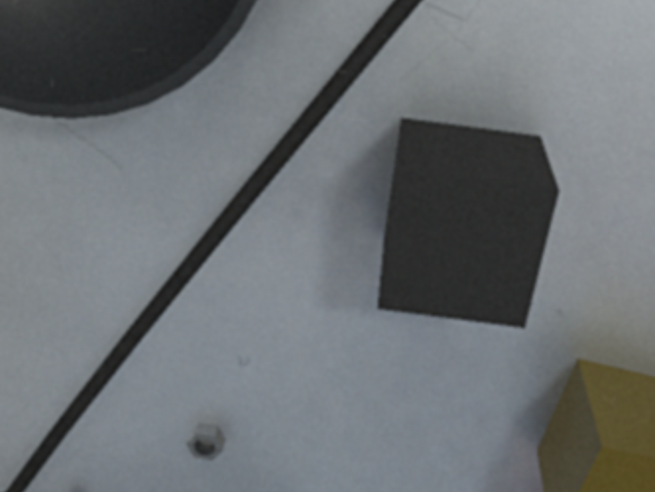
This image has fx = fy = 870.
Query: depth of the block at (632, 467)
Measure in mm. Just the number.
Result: 205
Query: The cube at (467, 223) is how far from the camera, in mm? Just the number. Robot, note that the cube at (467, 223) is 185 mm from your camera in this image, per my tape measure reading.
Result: 185
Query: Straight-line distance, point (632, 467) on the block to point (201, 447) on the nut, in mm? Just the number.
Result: 126
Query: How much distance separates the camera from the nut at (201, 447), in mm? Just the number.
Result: 261
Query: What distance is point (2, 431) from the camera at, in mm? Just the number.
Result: 268
